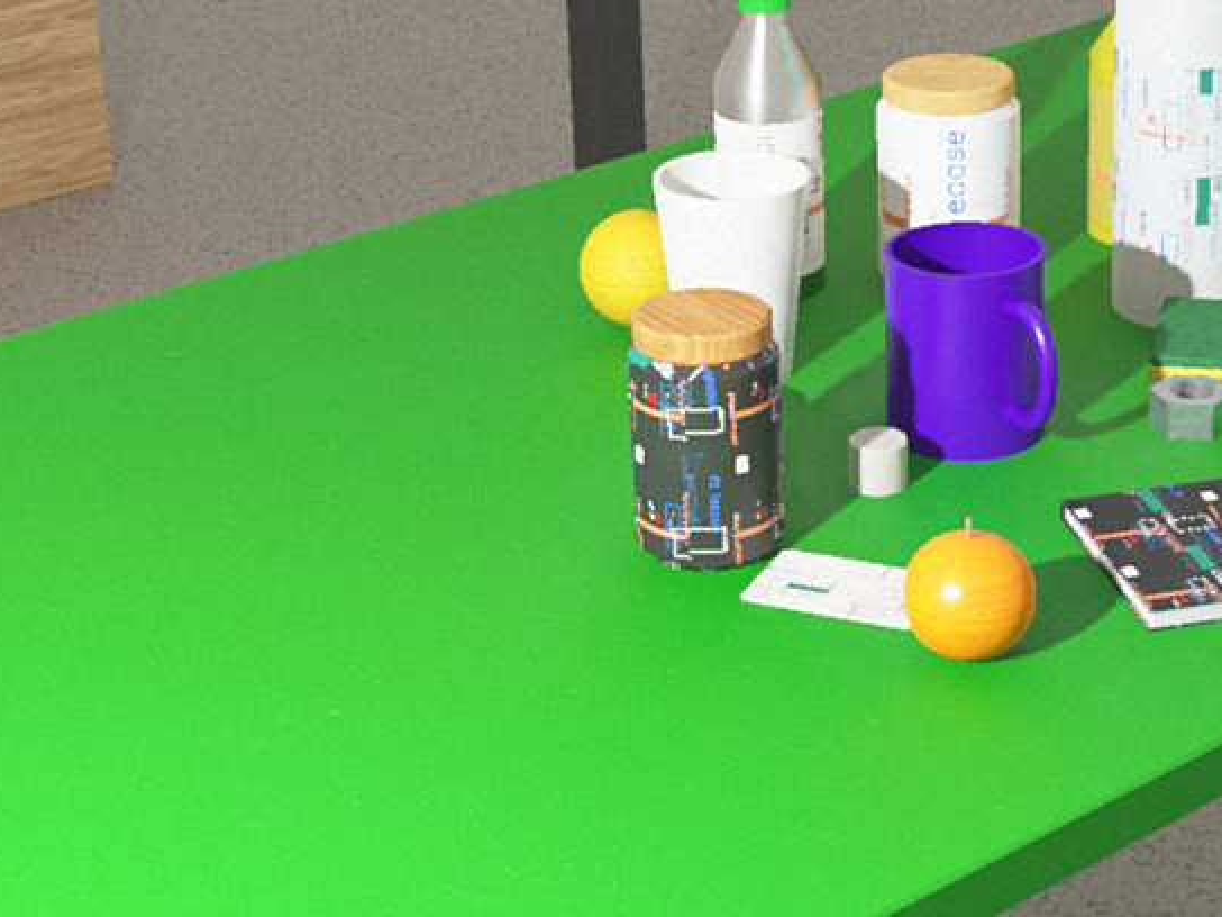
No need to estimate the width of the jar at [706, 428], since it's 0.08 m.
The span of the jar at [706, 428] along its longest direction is 0.15 m.
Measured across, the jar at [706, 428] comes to 0.08 m.
